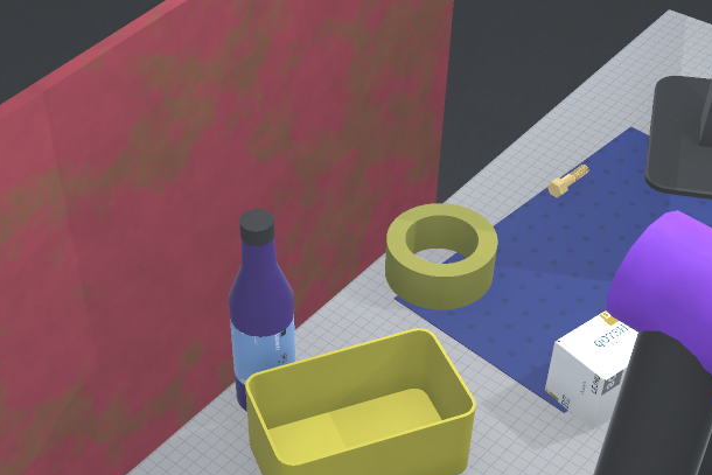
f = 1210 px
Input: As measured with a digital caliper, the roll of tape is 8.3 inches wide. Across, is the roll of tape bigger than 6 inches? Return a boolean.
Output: True
